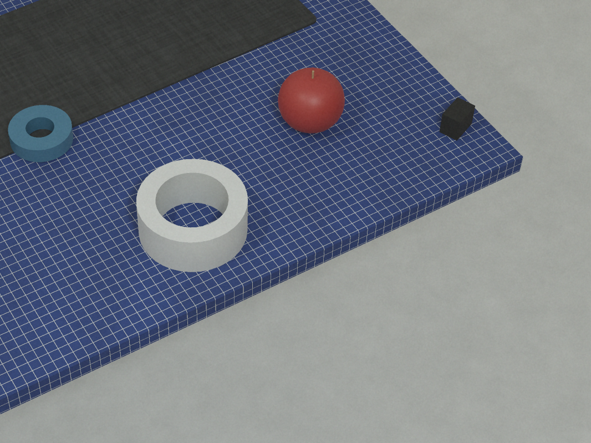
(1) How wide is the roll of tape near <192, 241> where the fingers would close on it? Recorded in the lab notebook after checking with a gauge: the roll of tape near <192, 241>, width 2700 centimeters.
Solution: 2700 centimeters can't be right. It looks like about 11 centimeters.
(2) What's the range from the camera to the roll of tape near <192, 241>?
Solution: 136 centimeters
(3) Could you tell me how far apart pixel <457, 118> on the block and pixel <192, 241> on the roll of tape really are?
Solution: 35 centimeters
